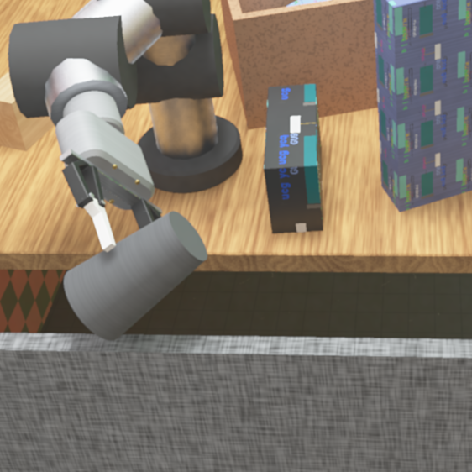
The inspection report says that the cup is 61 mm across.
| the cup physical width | 61 mm |
